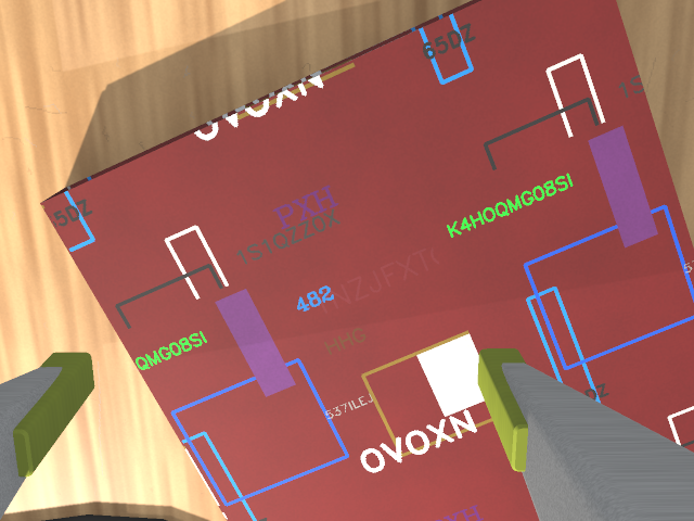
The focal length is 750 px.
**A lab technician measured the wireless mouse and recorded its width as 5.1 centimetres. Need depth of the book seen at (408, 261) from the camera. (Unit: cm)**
About 21.7 cm

